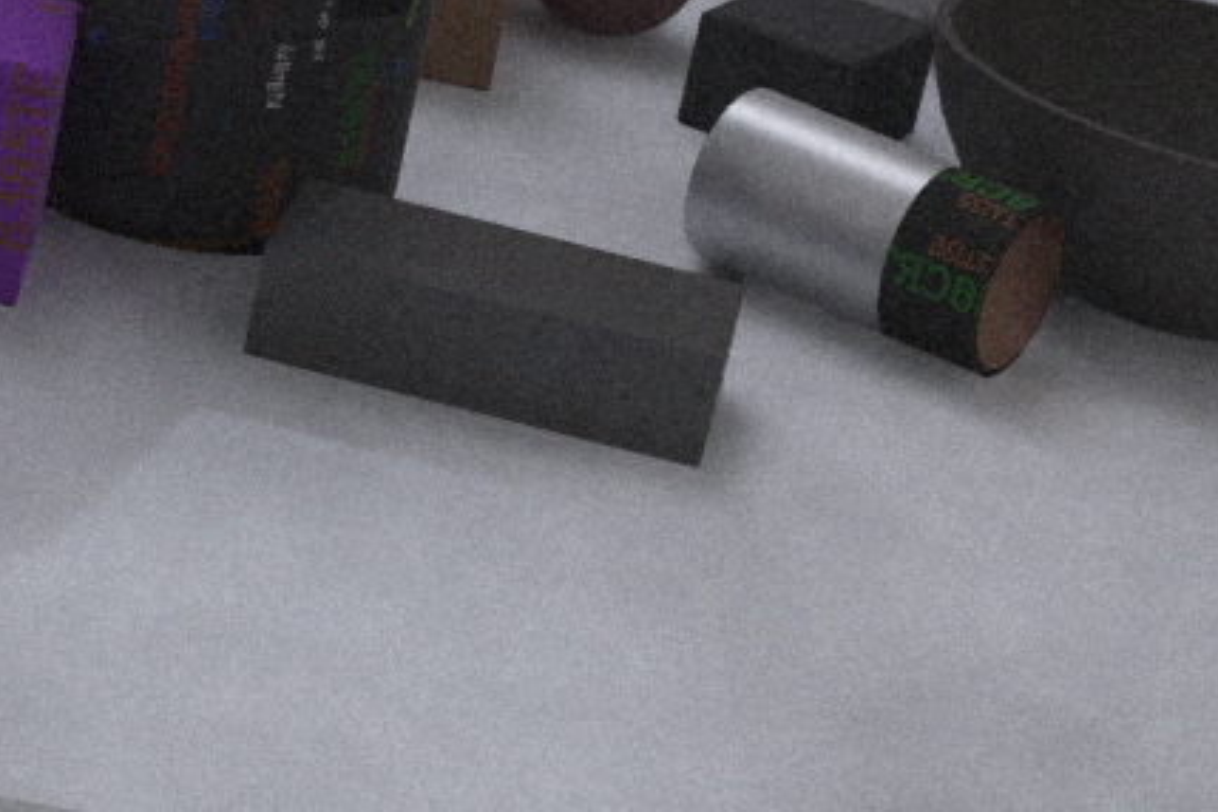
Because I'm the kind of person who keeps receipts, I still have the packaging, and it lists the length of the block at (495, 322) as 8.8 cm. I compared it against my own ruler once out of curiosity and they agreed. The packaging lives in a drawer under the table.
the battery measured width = 3.7 cm
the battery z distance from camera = 81.1 cm
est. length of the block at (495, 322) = 8.8 cm
